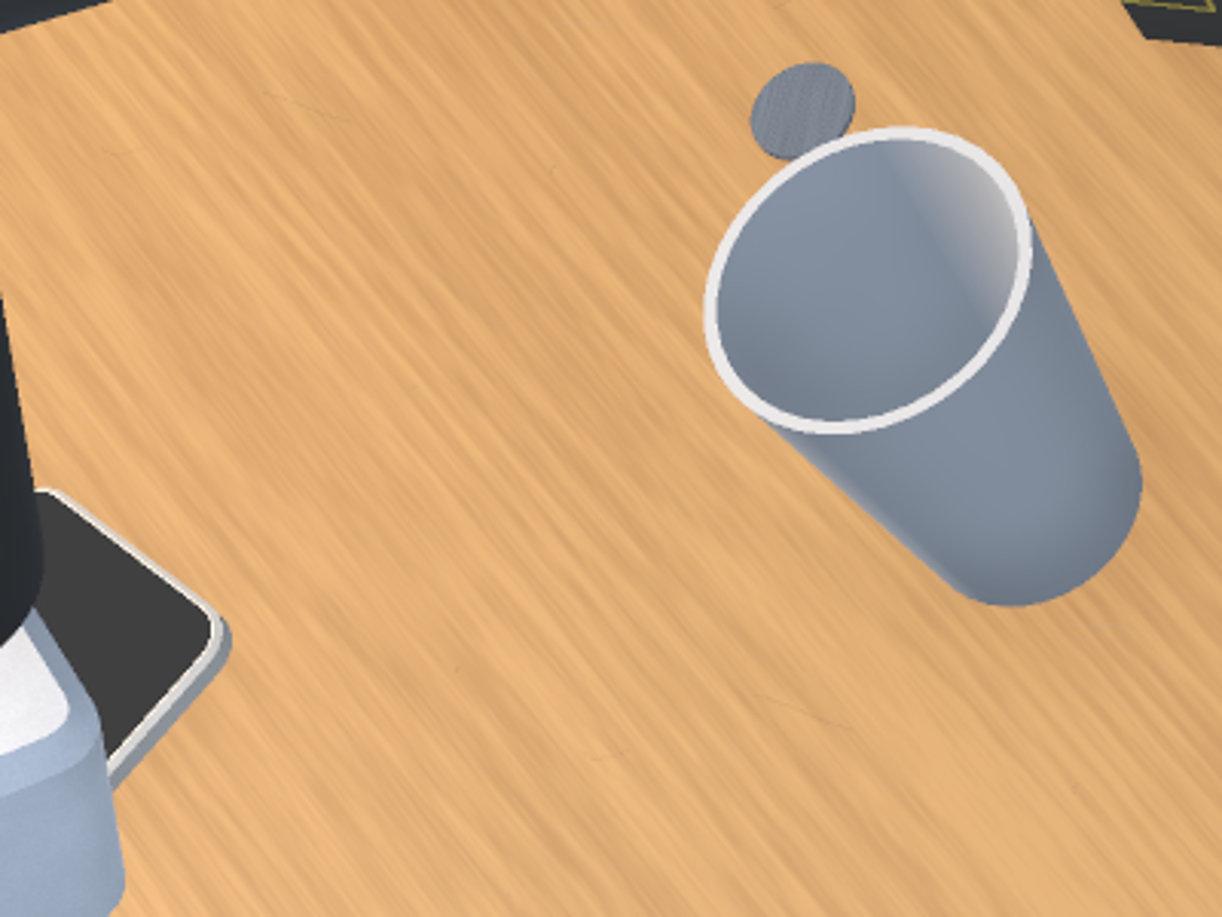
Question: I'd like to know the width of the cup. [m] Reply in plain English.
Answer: The span of the cup from edge to edge is 0.07 meters.

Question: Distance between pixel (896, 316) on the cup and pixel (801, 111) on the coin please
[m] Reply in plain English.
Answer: A straight line from pixel (896, 316) on the cup to pixel (801, 111) on the coin would be 0.11 meters long.

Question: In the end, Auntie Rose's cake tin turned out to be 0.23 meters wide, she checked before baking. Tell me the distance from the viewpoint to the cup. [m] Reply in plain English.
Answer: Relative to the camera, the cup sits at a depth of 1.79 meters.

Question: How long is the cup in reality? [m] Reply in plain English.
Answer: The true length of the cup, not its pixel size, is 0.11 meters.

